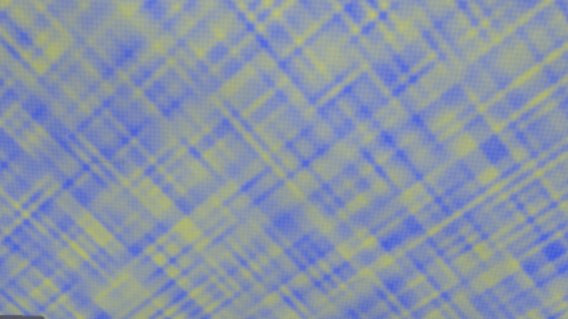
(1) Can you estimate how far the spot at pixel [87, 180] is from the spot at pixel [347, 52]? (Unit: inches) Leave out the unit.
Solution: 3.1
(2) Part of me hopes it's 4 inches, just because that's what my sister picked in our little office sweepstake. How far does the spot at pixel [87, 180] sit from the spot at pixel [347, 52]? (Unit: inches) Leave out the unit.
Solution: 3.1
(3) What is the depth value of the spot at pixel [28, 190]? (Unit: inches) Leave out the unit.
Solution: 5.5
